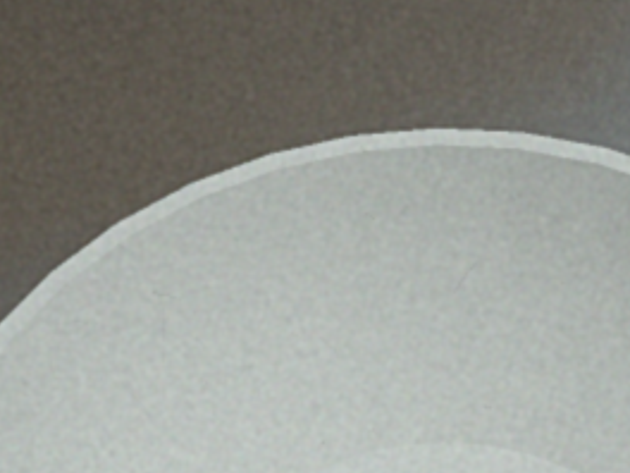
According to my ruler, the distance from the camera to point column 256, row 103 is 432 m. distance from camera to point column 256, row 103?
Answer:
About 432 millimeters, going by the photo. Is 432 m a typo?
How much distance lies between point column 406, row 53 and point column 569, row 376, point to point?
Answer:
79 millimeters.
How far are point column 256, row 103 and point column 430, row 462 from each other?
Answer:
80 millimeters.
